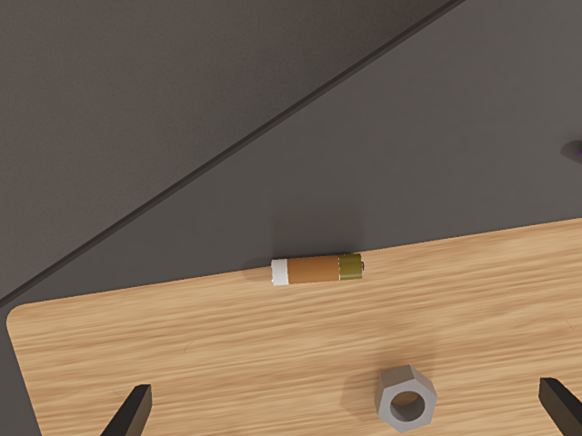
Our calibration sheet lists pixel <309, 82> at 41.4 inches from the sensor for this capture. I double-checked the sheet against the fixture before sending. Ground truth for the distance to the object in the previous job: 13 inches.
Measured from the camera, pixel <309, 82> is 41.4 inches away.
